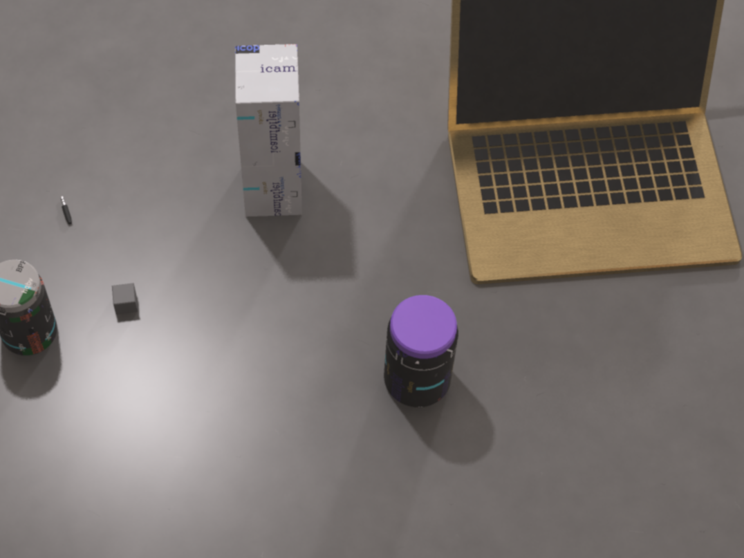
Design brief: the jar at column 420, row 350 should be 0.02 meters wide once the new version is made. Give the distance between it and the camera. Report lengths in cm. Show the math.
Physical size ≈ 7.1 cm
Edges: (386, 347), (454, 354)
Apparent size = √((454 - 386)² + (354 - 347)²) = 68 px
Focal length ≈ 1510 px
Depth = focal length · physical size / apparent size = 1510 · 7.1 / 68 = 157.7 cm
